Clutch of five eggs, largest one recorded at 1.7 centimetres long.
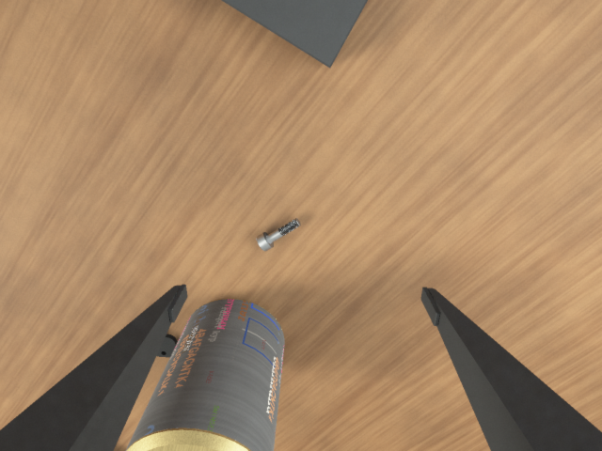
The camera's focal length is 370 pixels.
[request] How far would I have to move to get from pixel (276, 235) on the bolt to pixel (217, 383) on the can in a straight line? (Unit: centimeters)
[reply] I get 9.1 centimetres.
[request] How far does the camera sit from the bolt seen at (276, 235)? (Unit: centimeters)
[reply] 23.6 centimetres or so.
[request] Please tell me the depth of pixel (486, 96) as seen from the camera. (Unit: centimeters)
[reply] 20.6 centimetres or so.
